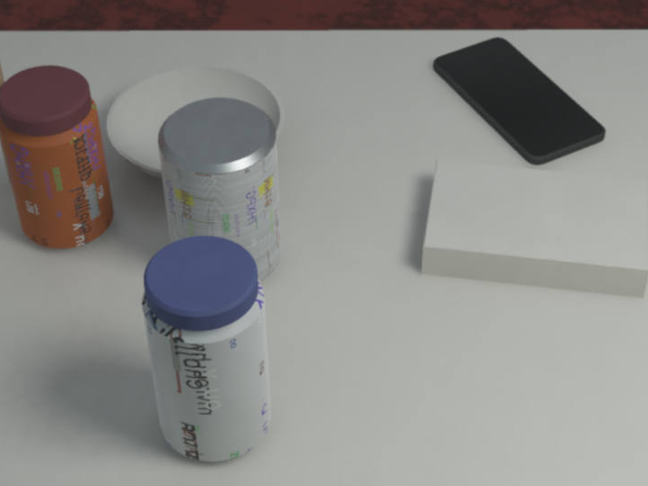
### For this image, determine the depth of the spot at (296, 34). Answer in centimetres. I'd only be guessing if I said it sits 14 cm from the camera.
107.8 cm.

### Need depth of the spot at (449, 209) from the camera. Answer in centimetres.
88.4 cm.

